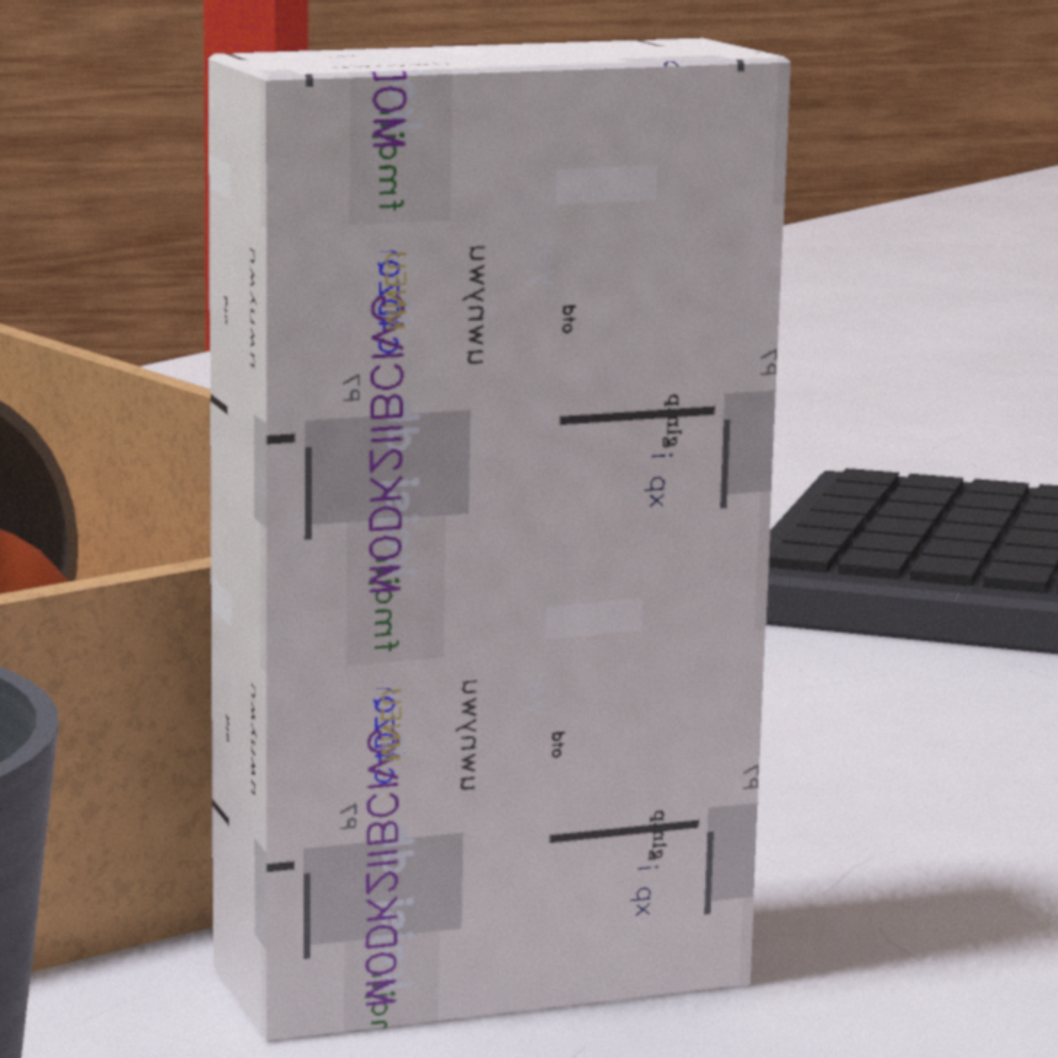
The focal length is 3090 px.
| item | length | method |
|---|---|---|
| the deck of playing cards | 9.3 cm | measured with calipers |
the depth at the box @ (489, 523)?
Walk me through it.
Physical size ≈ 17.8 cm
Opposite edges: (499, 45), (504, 1013)
Size in pixels = √((504 - 499)² + (1013 - 45)²) = 968 px
Depth = focal length · physical size / size in pixels = 3090 · 17.8 / 968 = 56.8 cm
